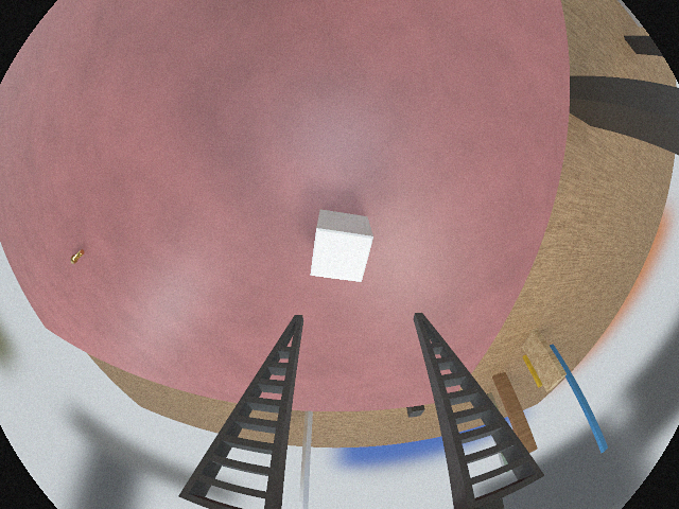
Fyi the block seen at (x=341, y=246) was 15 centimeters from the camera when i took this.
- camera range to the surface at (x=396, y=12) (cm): 10
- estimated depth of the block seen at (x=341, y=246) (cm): 15
